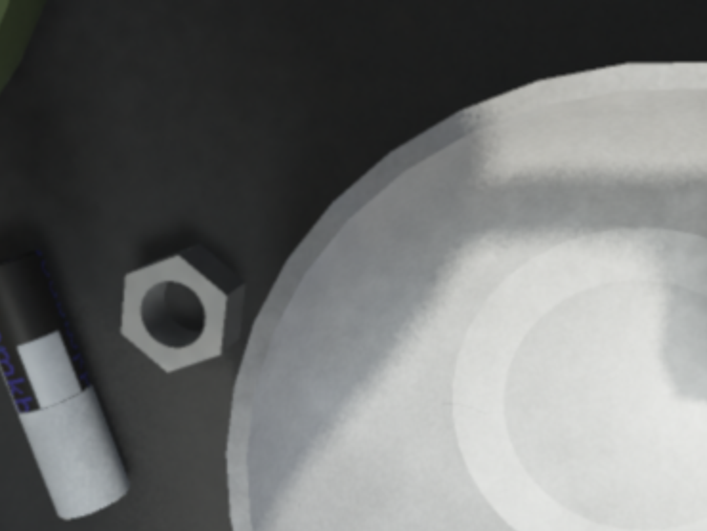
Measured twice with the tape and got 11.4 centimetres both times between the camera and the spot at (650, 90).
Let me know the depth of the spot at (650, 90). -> 11.4 centimetres
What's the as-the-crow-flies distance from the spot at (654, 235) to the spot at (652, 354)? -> approximately 2 centimetres
